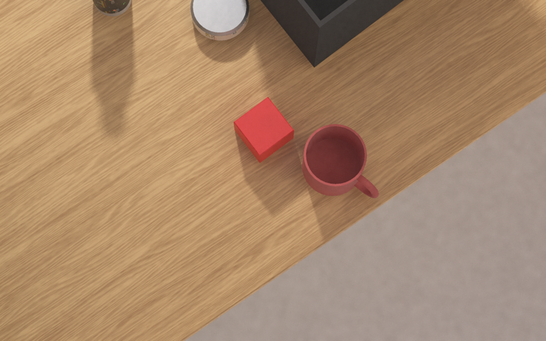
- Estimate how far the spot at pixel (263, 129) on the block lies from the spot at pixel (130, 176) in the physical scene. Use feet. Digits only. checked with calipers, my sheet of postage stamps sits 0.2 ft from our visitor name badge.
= 0.7
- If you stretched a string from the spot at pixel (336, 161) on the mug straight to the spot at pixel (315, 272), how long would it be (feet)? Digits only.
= 3.1
